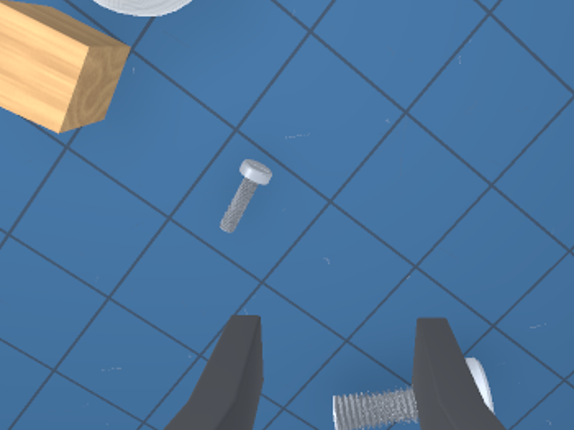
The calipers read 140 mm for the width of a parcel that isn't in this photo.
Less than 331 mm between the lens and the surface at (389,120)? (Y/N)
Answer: Y.
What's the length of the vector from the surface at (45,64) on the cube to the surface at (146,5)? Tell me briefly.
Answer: Just about 48 mm.
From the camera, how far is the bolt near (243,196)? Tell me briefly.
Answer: Somewhere near 231 mm.
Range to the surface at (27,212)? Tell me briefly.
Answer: It's 258 mm away.
